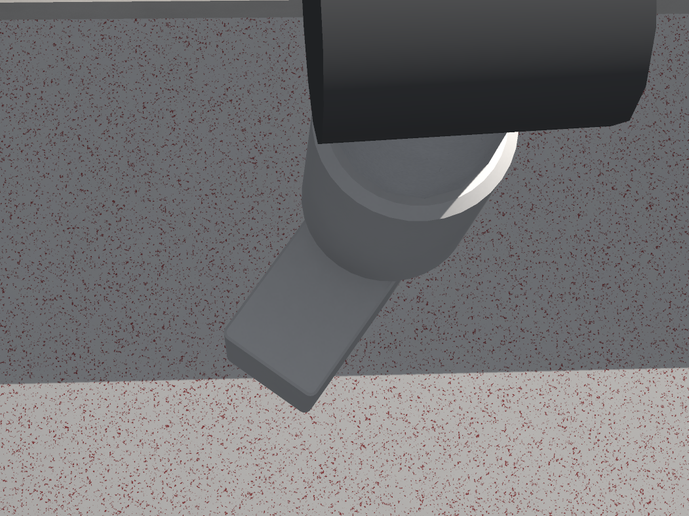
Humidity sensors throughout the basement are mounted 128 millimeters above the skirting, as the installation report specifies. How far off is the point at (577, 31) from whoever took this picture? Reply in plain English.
The distance from the camera to the point at (577, 31) is 224 millimeters.
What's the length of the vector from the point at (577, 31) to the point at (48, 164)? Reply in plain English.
The 3D distance between the point at (577, 31) and the point at (48, 164) comes to 1219 millimeters.
